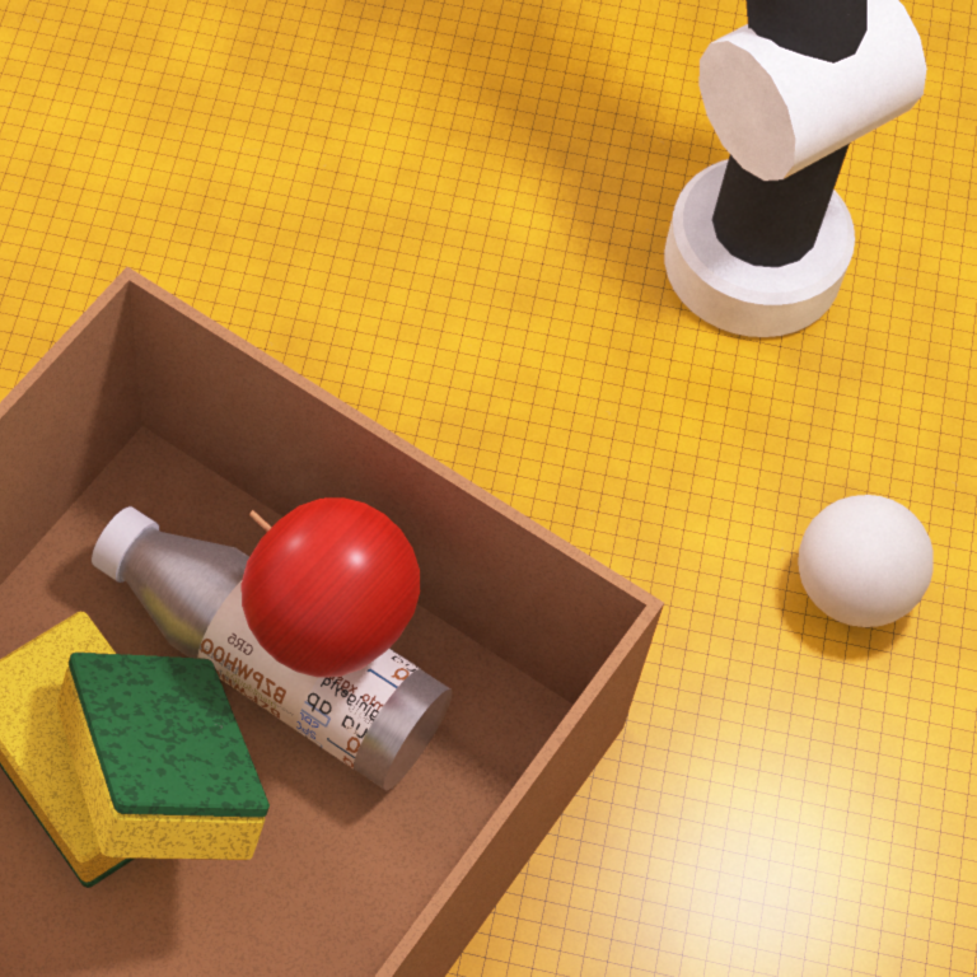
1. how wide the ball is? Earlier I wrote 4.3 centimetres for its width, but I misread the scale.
5.5 centimetres
